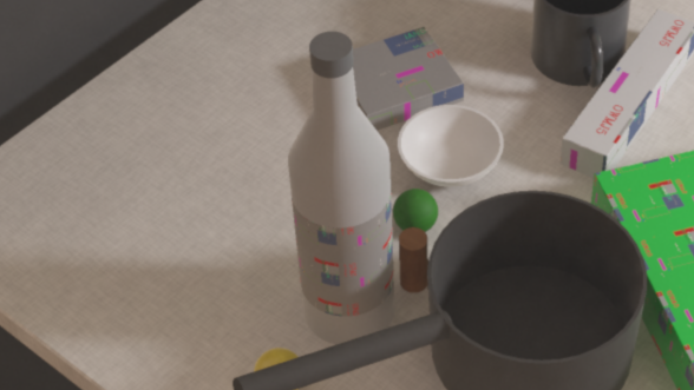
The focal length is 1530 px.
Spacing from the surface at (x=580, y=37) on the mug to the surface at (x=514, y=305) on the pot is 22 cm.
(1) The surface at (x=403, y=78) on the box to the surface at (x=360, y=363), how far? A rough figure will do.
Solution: about 30 cm
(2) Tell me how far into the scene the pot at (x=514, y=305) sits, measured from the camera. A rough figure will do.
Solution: about 101 cm
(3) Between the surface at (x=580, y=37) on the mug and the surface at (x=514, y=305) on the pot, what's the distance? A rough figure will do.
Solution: 22 cm
